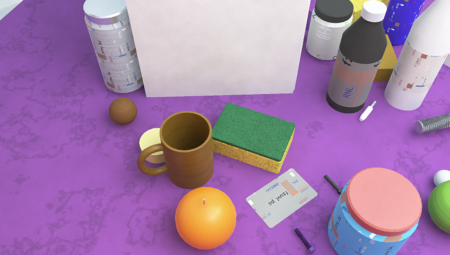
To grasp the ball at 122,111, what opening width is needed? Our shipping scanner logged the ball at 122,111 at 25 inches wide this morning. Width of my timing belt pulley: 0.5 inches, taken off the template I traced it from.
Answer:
25 inches can't be right. It looks like about 1.6 inches.
